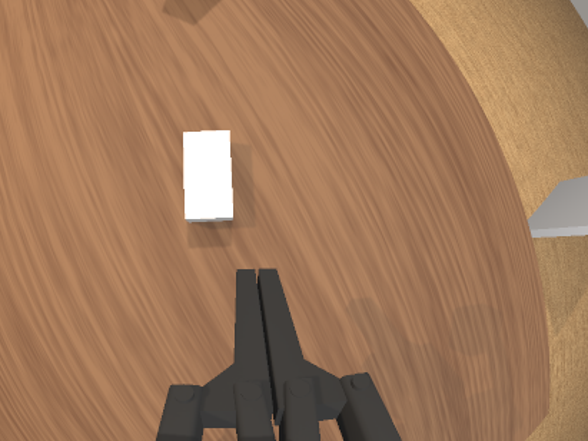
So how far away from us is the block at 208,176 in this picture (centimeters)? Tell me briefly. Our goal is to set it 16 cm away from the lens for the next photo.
About 19.3 cm.
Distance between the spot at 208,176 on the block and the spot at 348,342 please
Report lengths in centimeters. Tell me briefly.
I get 16.7 cm.
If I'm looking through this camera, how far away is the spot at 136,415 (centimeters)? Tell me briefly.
Close to 18.7 cm.
